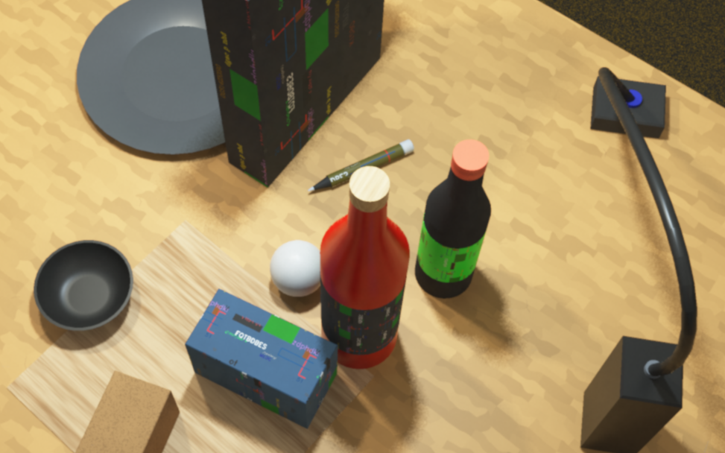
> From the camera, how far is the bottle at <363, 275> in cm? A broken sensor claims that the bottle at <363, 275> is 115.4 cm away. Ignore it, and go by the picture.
Around 85 centimetres.
